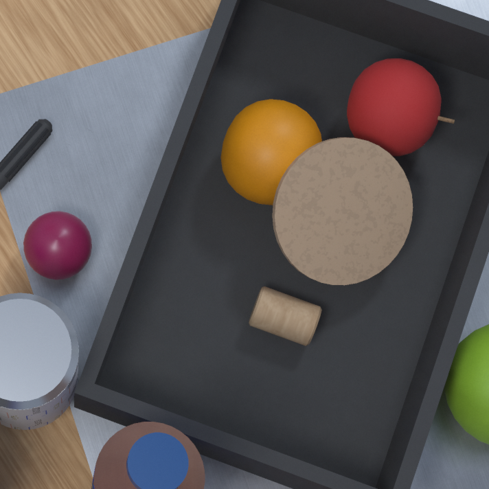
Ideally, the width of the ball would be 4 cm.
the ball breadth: 4.2 cm
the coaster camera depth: 108.6 cm
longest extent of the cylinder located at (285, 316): 4 cm
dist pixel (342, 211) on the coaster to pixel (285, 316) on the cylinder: 7.3 cm
